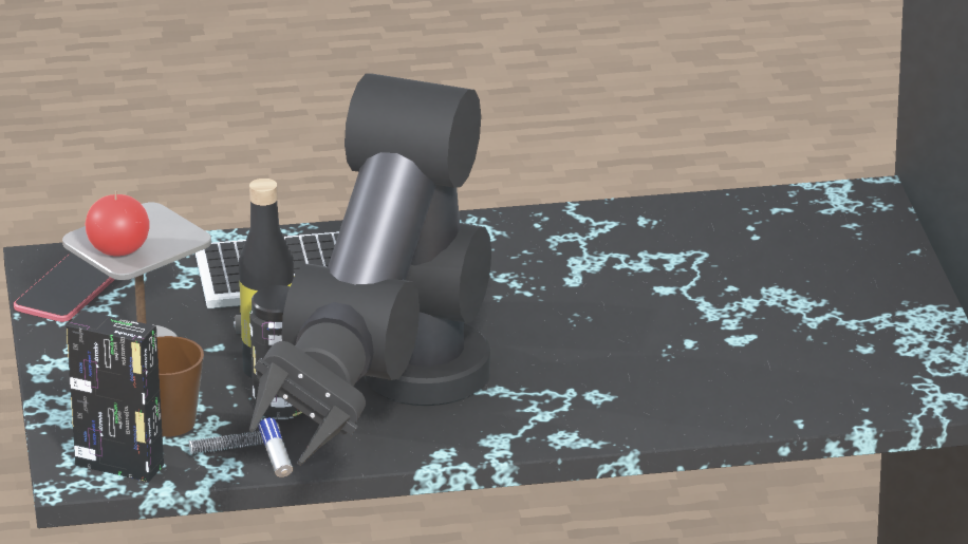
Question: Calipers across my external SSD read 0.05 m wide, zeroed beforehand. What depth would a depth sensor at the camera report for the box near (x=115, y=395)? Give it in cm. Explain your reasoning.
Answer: Real size ≈ 9.7 cm
Opposite edges: (71, 398), (158, 393)
Size in the image = √((158 − 71)² + (398 − 393)²) = 87 px
Focal length ≈ 4420 px
Distance = focal length × real size / size in the image = 4420 × 9.7 / 87 = 492.8 cm
